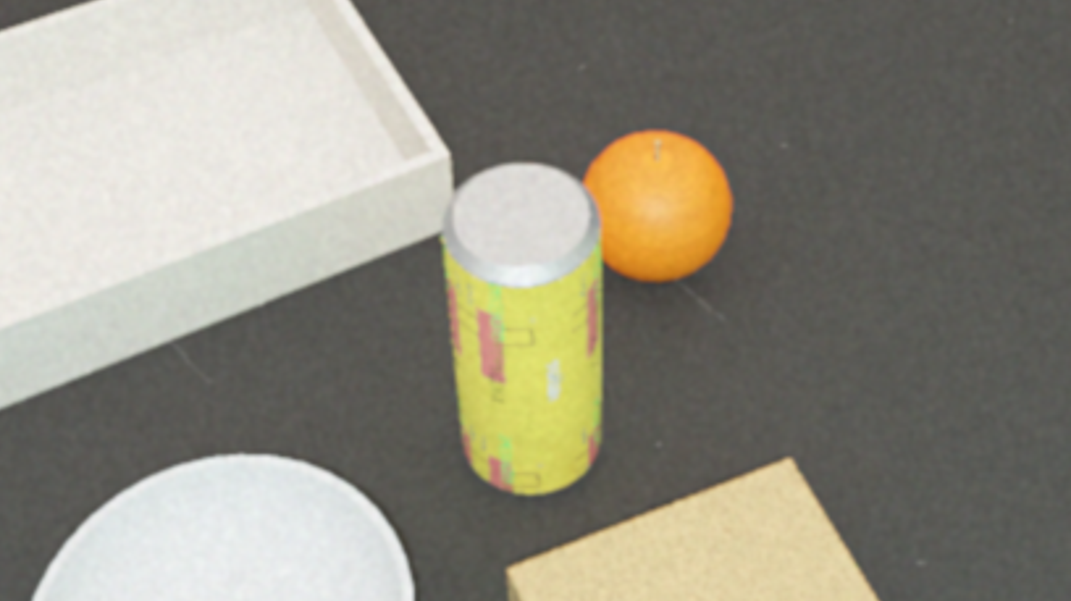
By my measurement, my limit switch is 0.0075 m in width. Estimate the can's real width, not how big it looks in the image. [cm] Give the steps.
Distance from the camera ≈ 55.7 cm
Edge pixels: (452, 329), (599, 329)
Size in pixels = 599 - 452 = 147 px
Focal length ≈ 1620 px
True size = distance from the camera * size in pixels / focal length = 55.7 * 147 / 1620 = 5.1 cm
